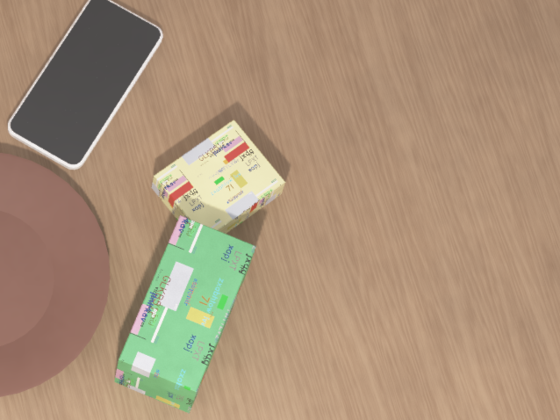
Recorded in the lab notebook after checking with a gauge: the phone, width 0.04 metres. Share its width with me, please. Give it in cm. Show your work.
True size ≈ 4.0 cm, as given
So the width is 4.0 cm.
